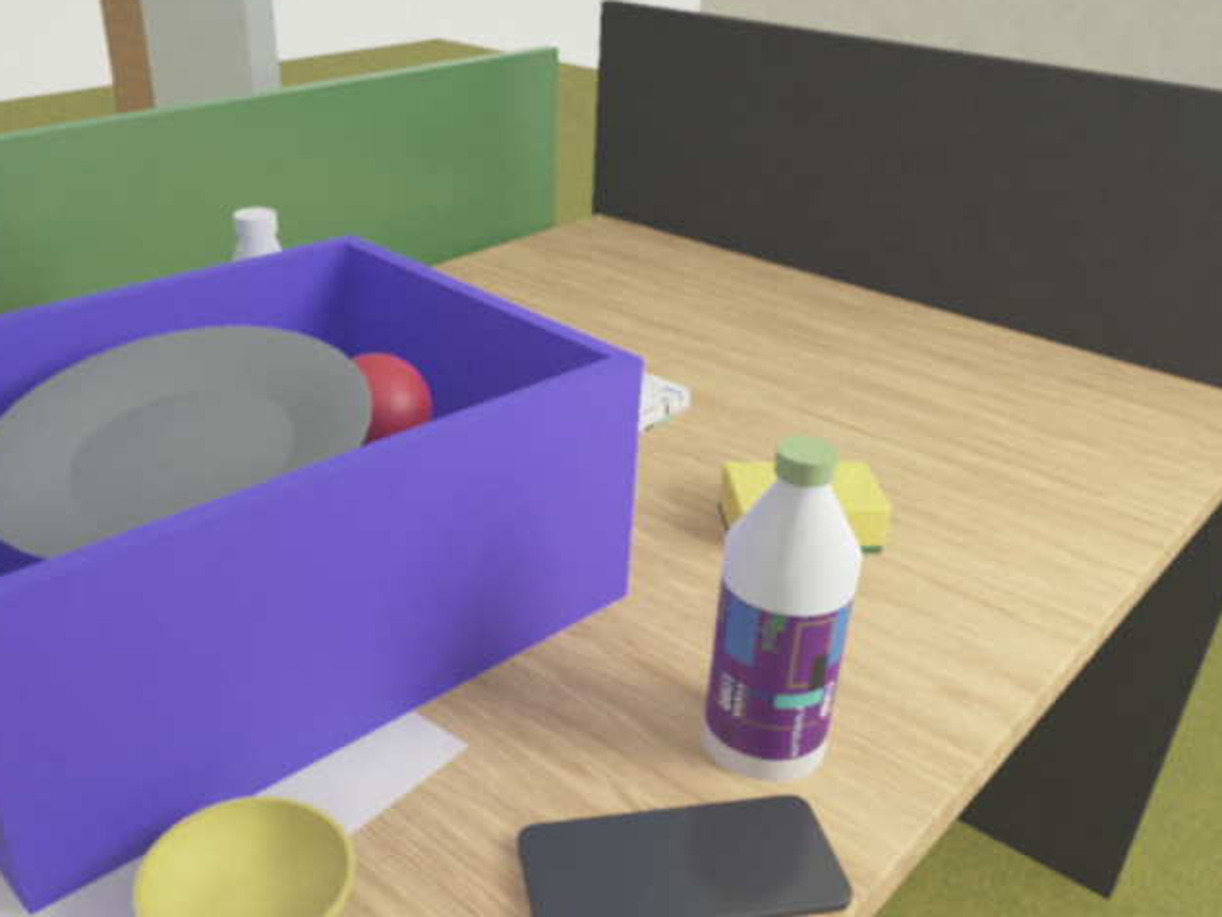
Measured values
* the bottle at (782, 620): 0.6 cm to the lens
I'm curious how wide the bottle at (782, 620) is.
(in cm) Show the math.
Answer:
0.6 cm can't be right, so I'll go by the picture.
Distance ≈ 60.3 cm
Endpoints: (717, 599), (850, 616)
Size in pixels = √((850 - 717)² + (616 - 599)²) = 134 px
Focal length ≈ 1180 px
Physical size = distance · size in pixels / focal length = 60.3 · 134 / 1180 = 6.8 cm
